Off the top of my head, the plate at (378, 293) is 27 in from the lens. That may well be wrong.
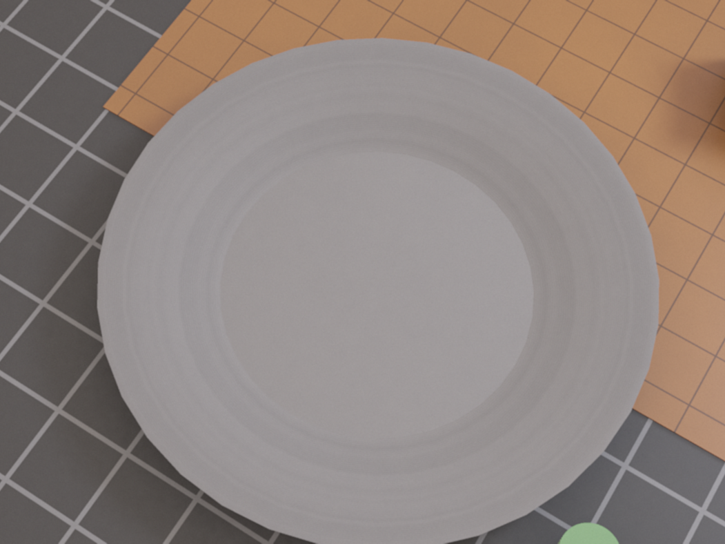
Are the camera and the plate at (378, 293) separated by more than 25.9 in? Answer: no
